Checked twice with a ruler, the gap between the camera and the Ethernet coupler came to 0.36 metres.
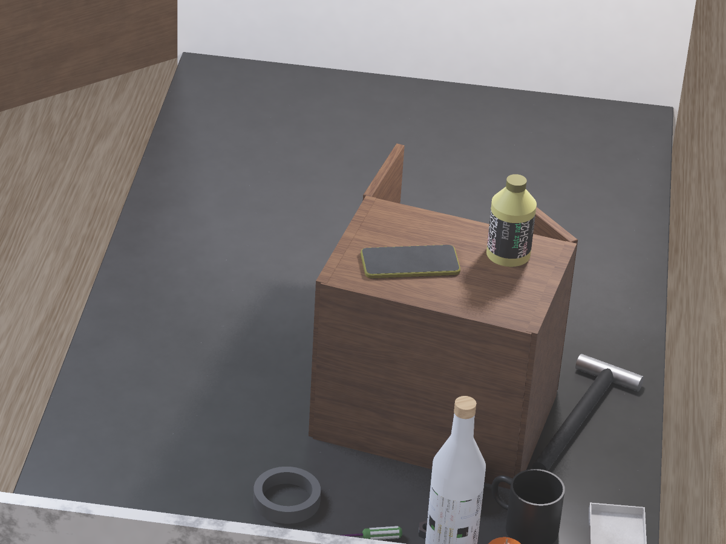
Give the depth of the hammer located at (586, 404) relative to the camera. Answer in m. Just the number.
3.52

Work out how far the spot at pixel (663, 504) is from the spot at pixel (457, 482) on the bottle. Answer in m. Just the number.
1.54

